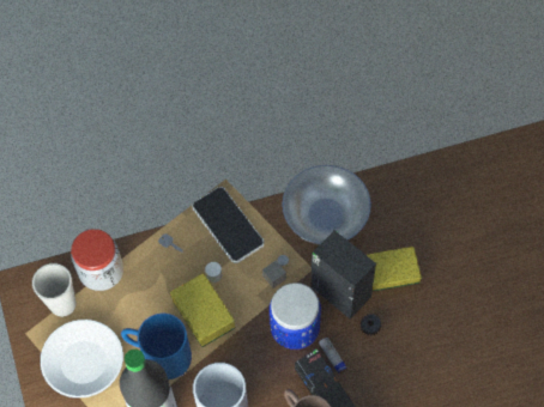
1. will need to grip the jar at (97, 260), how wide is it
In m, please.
0.08 meters
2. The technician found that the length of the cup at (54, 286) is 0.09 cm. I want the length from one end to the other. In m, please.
0.09 cm can't be right. It looks like about 0.09 meters.
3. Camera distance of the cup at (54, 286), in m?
2.13 meters
